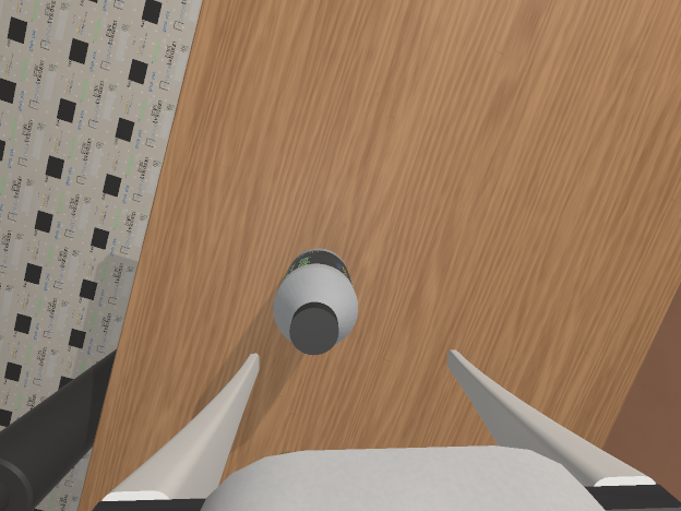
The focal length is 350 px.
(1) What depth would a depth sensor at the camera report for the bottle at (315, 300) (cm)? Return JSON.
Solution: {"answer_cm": 23}
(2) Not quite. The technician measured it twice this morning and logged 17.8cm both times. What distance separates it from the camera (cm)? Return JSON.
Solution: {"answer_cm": 17.8}
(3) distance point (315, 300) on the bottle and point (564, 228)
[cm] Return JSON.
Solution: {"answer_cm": 22.3}
